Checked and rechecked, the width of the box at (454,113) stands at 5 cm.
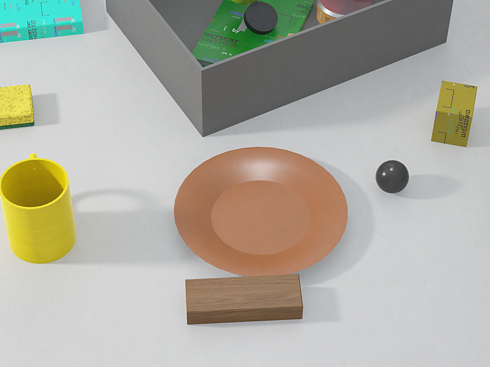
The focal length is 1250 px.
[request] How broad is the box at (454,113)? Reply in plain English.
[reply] The box at (454,113) measures 5 cm across.
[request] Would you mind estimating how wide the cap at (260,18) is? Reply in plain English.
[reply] The physical width of the cap at (260,18) comes out to 5 cm.
